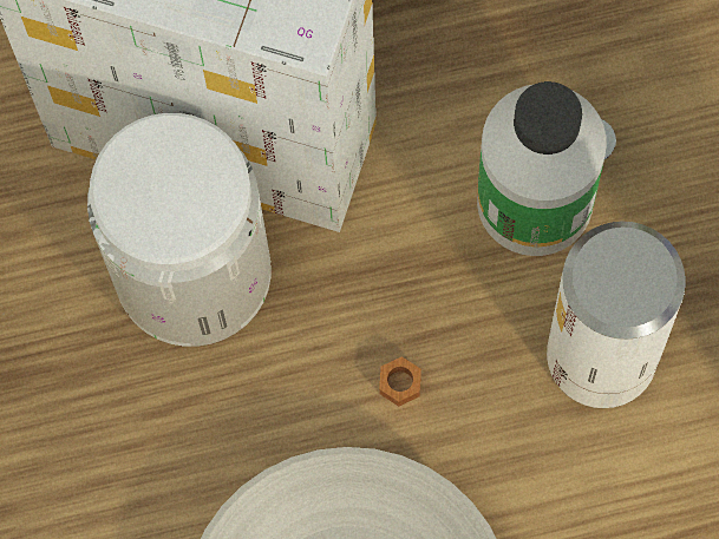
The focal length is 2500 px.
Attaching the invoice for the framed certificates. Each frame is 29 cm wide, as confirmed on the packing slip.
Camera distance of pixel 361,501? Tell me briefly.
The range from the camera to pixel 361,501 is 117.1 cm.

